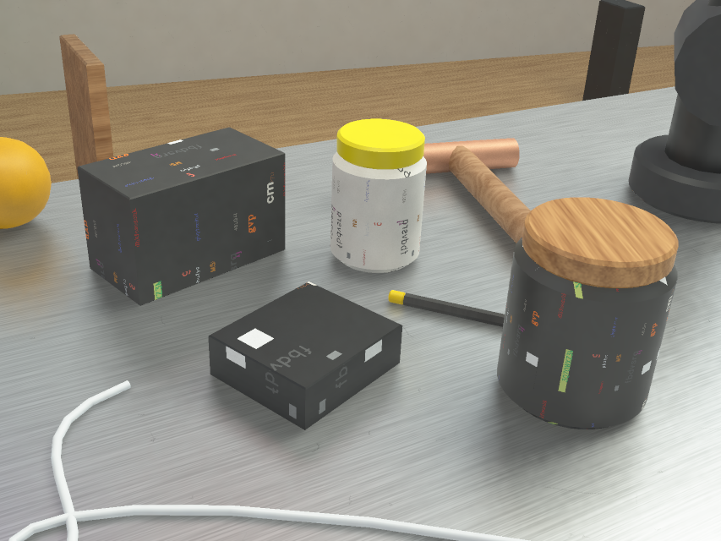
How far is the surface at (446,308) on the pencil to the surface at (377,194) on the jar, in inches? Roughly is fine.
3 in
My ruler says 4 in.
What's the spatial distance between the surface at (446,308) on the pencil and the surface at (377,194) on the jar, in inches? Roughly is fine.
4 in
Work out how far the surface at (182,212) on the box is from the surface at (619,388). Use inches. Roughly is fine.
13 in
